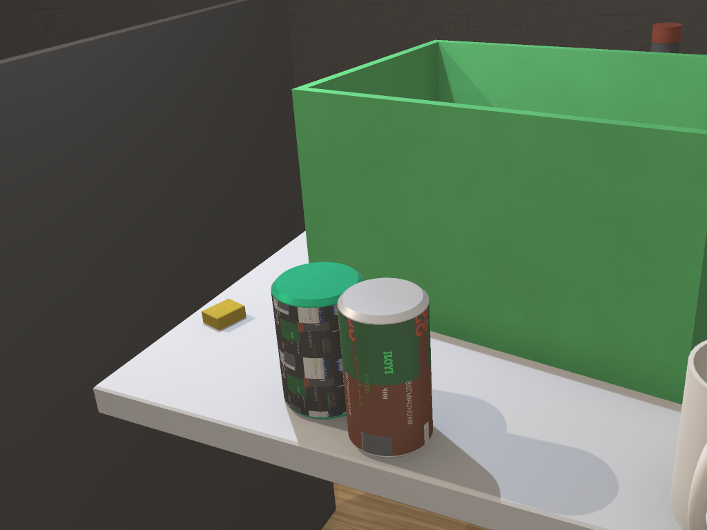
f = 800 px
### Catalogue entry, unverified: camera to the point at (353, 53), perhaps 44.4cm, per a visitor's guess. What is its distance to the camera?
approximately 417.8cm

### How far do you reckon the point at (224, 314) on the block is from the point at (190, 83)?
approximately 50.2cm

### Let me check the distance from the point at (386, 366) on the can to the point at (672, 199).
approximately 23.8cm

